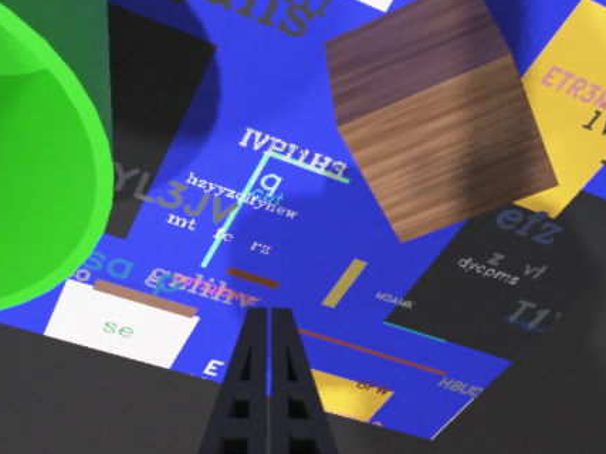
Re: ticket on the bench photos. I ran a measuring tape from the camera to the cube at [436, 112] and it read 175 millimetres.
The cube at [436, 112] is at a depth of 175 millimetres.
